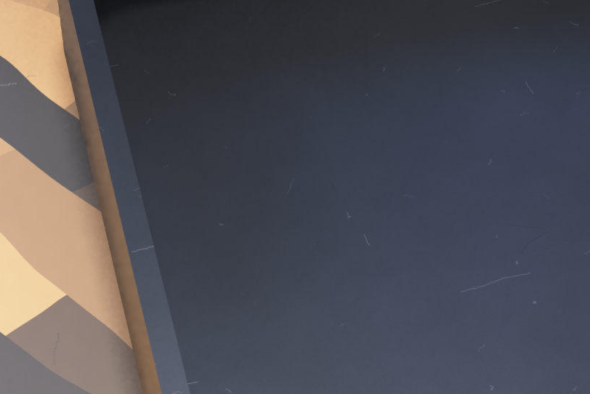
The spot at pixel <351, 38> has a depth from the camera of 97.1cm.
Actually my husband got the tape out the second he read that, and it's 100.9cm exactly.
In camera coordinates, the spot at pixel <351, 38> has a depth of 100.9cm.
